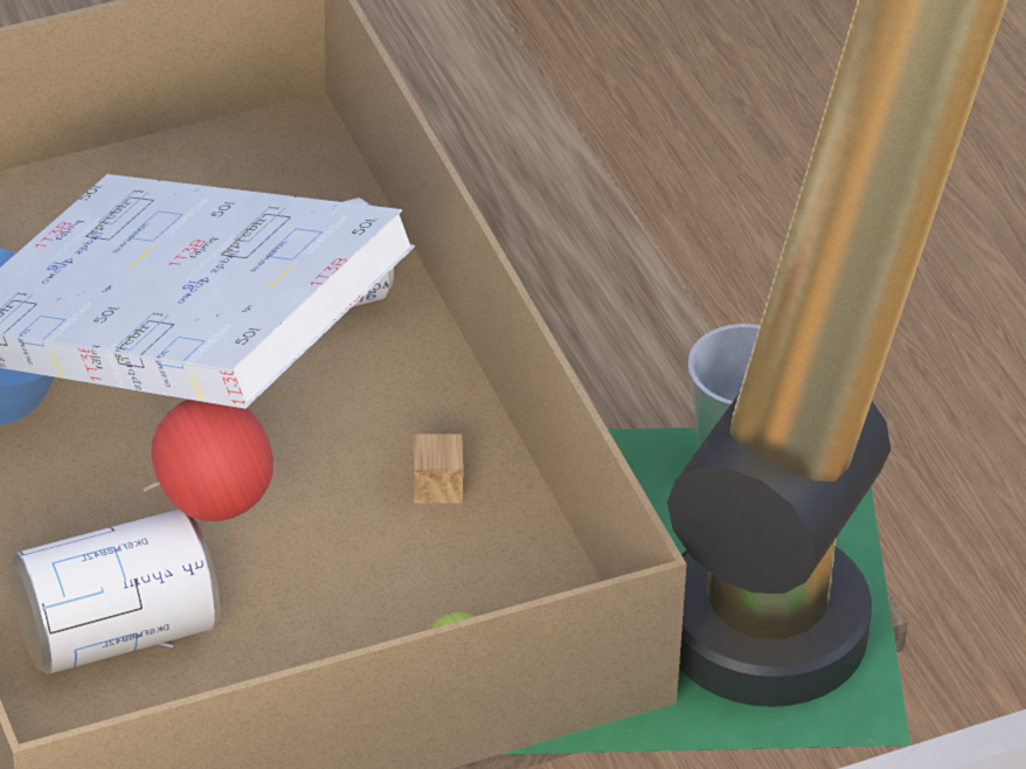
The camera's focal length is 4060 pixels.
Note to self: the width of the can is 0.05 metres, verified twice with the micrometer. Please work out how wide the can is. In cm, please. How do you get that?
Actual span = 5.0 cm (given)
Answer: 5.0 cm
